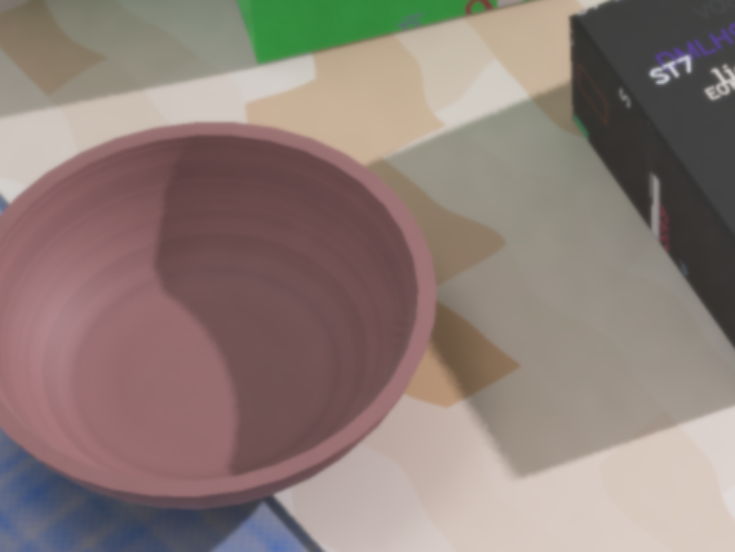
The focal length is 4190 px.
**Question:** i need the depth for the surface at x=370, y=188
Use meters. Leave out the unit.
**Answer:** 0.704

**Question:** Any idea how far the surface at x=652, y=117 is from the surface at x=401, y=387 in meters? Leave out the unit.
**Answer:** 0.067

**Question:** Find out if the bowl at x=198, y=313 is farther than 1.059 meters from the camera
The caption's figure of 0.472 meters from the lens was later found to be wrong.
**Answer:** no

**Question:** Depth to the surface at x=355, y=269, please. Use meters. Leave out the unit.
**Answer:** 0.709

